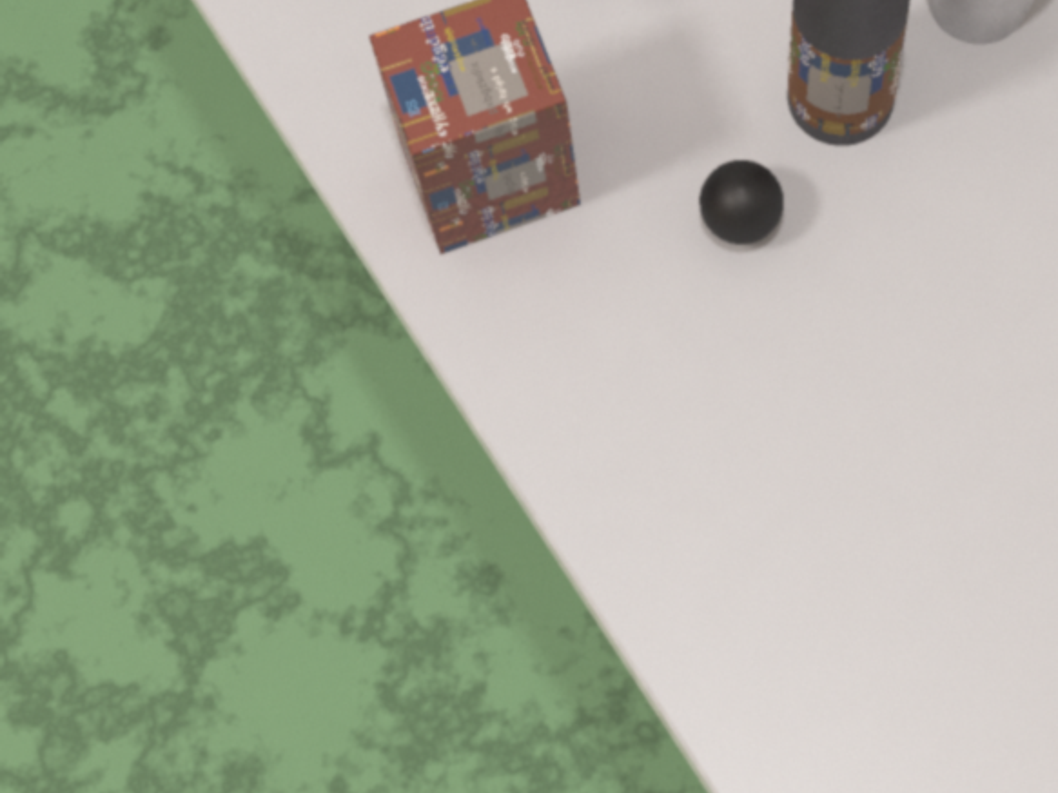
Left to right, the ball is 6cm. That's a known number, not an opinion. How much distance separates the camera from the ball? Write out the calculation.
True size = 6.0 cm (your figure)
Edge pixels: (699, 202), (783, 202)
Size in pixels = 783 − 699 = 84 px
Focal length ≈ 2500 px
Depth = focal length × true size ÷ size in pixels = 2500 × 6.0 ÷ 84 = 178.6 cm
